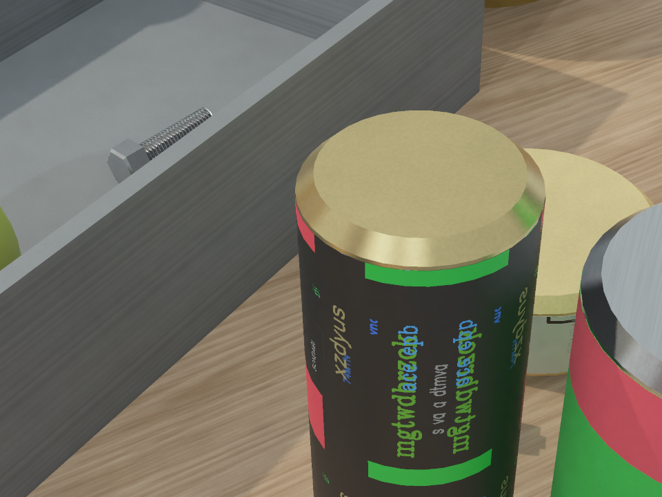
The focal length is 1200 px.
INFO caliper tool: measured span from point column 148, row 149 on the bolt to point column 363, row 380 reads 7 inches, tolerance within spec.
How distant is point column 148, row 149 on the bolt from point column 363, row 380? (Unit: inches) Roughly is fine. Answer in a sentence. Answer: Between point column 148, row 149 on the bolt and point column 363, row 380, the distance is 7 inches.
